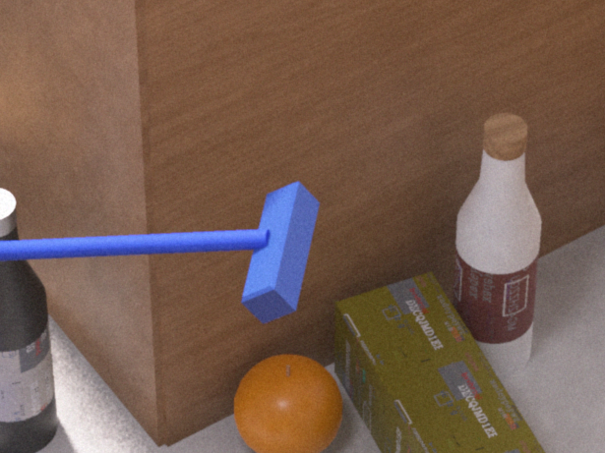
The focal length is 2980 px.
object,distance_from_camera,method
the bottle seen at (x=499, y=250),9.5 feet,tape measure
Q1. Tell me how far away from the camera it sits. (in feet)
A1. 9.5 feet

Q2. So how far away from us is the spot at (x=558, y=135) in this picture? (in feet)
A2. about 9.9 feet

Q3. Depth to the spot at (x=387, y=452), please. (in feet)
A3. about 9.7 feet

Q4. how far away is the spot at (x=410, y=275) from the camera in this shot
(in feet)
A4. about 9.9 feet

